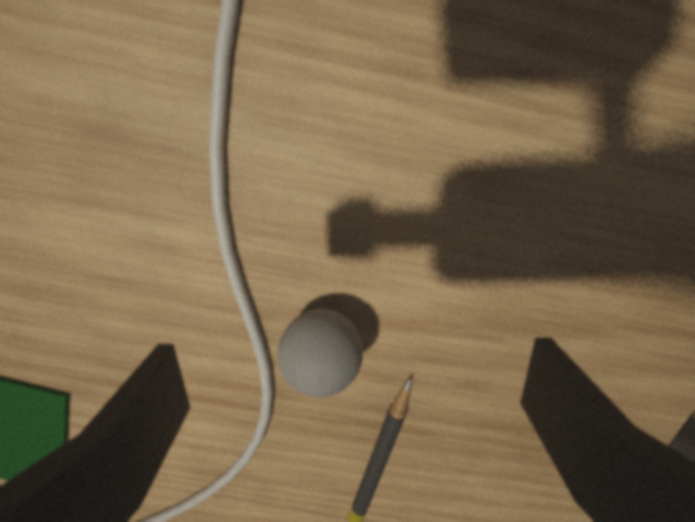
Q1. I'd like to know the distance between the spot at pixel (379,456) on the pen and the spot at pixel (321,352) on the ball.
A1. That's roughly 3.9 in.

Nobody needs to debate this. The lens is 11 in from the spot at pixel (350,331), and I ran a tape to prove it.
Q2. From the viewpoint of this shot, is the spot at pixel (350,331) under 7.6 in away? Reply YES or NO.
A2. NO

